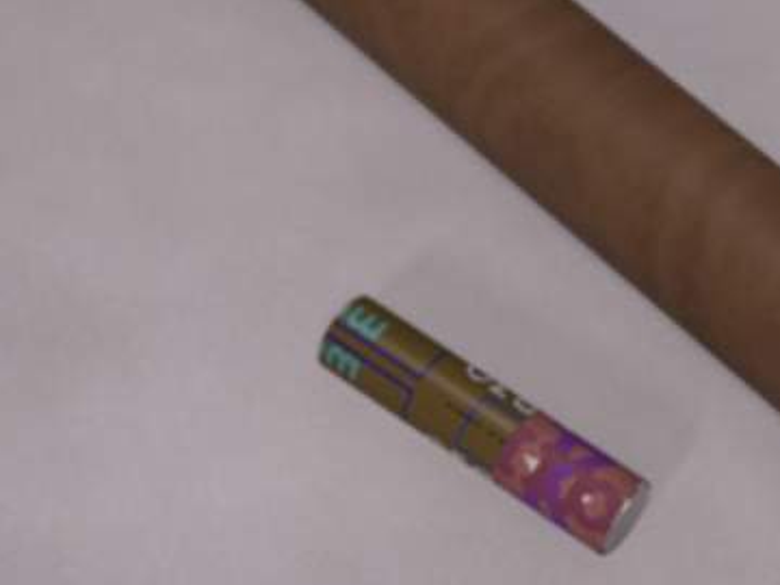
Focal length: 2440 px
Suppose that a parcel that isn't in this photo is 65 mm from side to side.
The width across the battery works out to 10 mm.
